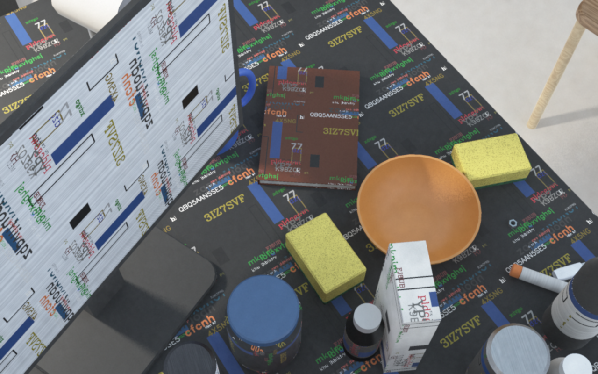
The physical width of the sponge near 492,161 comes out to 6.4 cm.
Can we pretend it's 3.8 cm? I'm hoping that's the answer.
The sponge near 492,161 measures 6.4 cm across.
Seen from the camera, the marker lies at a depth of 94.9 cm.
